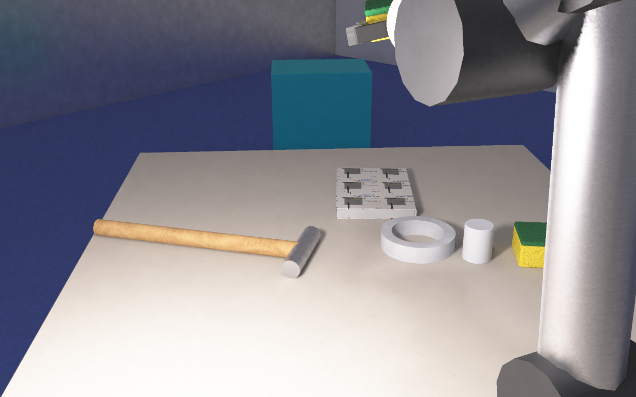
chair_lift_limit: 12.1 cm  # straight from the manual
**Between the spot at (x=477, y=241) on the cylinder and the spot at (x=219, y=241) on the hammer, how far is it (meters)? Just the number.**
0.359

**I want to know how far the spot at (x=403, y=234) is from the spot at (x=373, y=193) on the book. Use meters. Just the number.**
0.128

